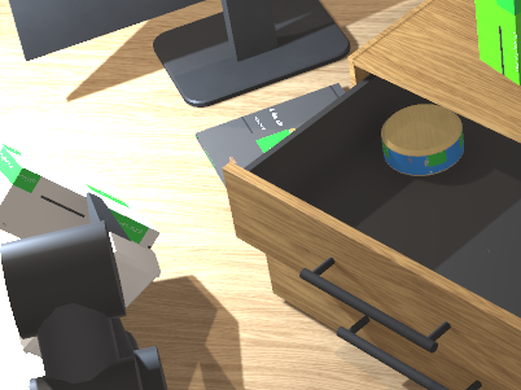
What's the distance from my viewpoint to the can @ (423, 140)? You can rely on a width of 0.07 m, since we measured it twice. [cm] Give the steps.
Real size ≈ 7.0 cm (as stated)
Endpoints: (381, 139), (463, 139)
Size in pixels = 463 − 381 = 82 px
Focal length ≈ 1910 px
Depth = focal length × real size / size in pixels = 1910 × 7.0 / 82 = 163.0 cm
